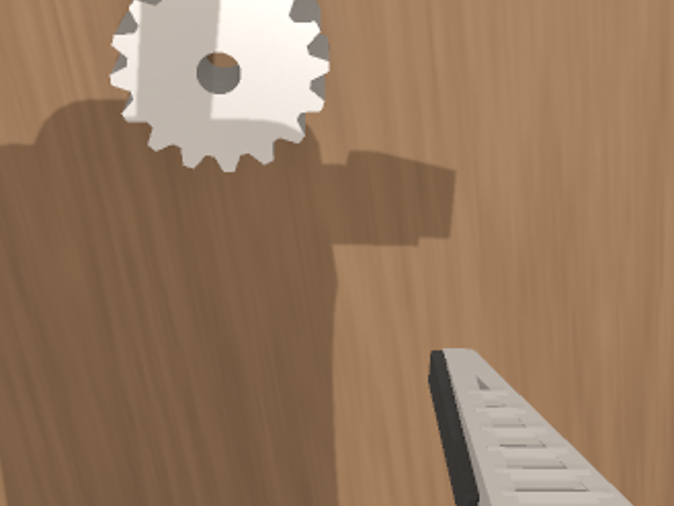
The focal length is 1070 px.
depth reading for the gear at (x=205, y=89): 21.4 centimeters.
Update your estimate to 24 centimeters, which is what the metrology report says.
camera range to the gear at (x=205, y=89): 24 centimeters.
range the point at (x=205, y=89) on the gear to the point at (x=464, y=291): 9.3 centimeters.
